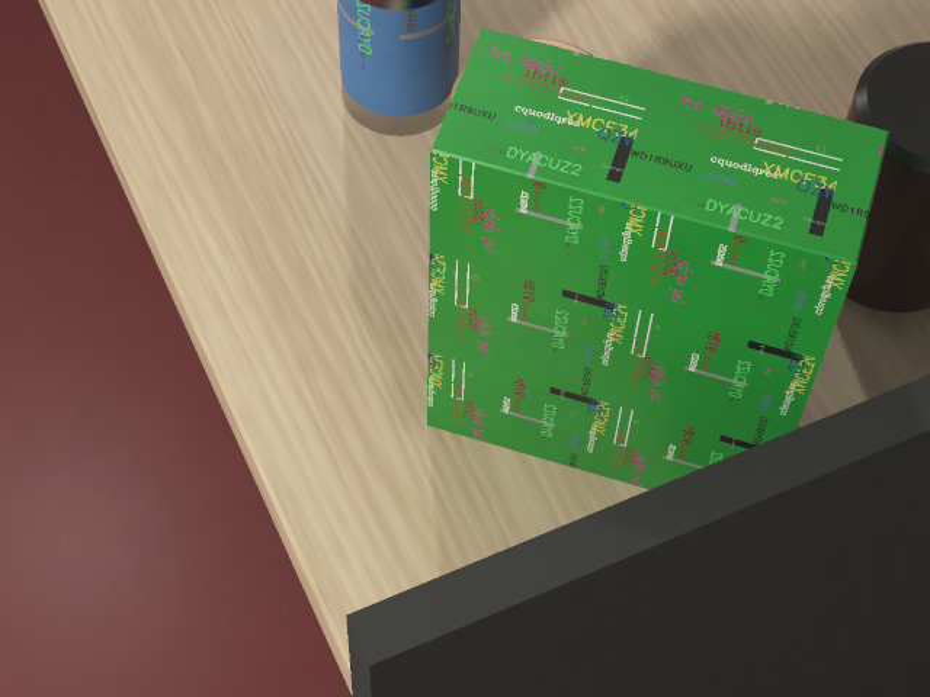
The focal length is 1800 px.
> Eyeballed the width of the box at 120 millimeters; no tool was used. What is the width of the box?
150 millimeters
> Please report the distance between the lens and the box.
643 millimeters
